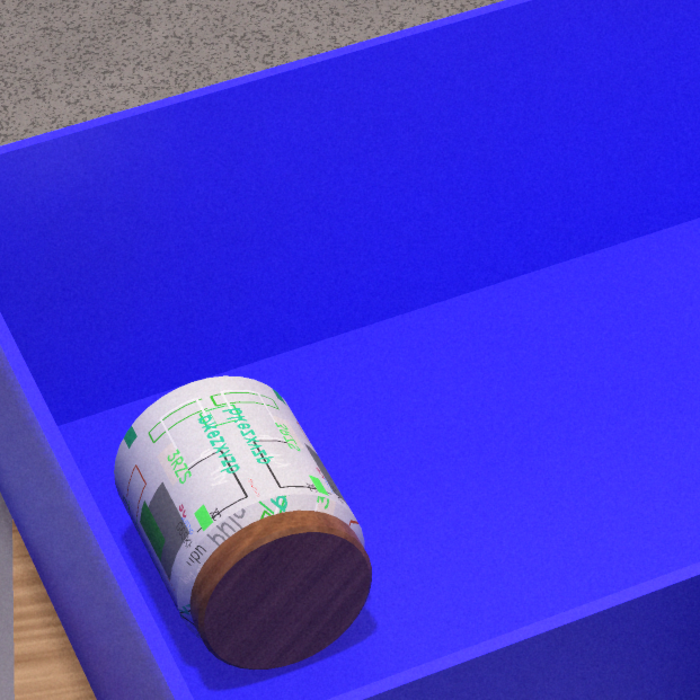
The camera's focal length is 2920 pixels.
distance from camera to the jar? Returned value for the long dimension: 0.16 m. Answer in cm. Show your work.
Physical size ≈ 16.0 cm (from the question)
Edge pixels: (169, 394), (316, 652)
Size in pixels = √((316 - 169)² + (652 - 394)²) = 297 px
Distance from the camera = focal length × physical size / size in pixels = 2920 × 16.0 / 297 = 157.3 cm
